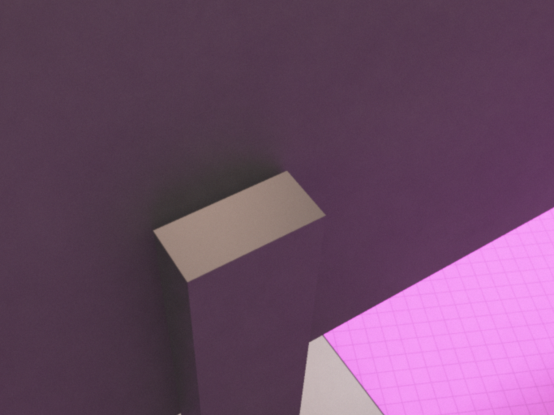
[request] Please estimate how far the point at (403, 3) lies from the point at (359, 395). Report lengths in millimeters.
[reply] Approximately 328 mm.
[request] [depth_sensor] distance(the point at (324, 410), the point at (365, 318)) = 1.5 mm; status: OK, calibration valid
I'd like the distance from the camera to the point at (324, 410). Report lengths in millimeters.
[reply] That's 501 mm.
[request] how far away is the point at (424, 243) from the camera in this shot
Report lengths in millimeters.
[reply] It's about 392 mm away.
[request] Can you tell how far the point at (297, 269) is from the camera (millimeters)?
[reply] The point at (297, 269) sits about 276 mm away.
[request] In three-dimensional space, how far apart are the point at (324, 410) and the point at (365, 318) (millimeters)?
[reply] It looks closer to 87 mm, so I'd double-check that 1.5 mm.
